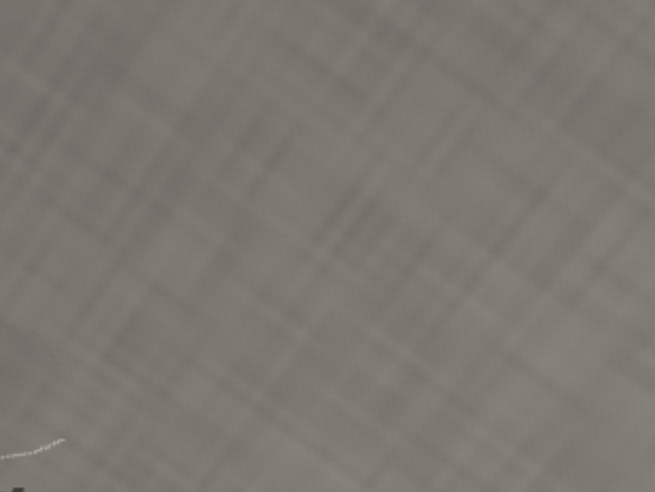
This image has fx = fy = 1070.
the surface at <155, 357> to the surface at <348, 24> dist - 9.4 centimetres
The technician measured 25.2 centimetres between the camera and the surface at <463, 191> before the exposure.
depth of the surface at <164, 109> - 24.8 centimetres
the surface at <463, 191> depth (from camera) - 25.2 centimetres
